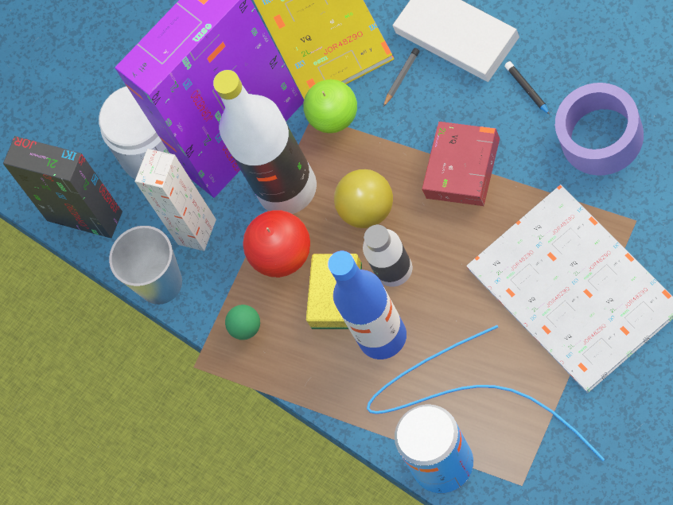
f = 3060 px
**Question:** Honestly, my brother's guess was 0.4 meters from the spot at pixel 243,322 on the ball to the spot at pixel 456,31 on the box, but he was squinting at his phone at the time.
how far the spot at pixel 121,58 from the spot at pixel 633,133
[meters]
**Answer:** That's roughly 0.7 meters.

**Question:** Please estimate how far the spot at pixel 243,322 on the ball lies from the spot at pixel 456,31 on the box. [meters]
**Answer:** Around 0.5 meters, point to point.

